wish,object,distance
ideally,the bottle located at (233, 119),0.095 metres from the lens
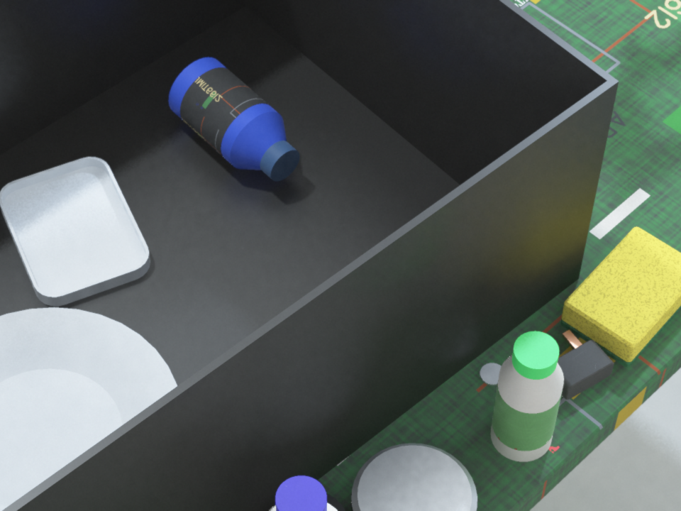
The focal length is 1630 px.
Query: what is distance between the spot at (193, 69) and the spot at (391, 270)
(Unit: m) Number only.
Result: 0.359
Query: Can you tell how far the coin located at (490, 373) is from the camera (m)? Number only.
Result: 1.195
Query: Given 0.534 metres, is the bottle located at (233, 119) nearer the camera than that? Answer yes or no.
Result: no
